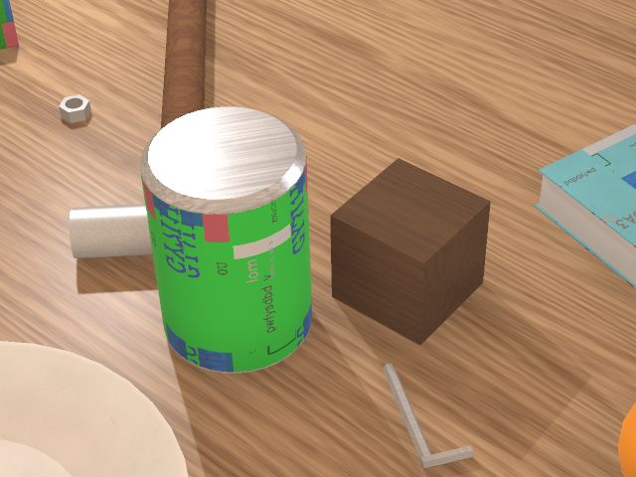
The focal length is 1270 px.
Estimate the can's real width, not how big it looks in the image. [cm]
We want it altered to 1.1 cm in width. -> ~7.2 cm.
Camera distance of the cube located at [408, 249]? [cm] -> ~59.3 cm.
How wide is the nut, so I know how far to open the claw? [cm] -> ~1.8 cm.
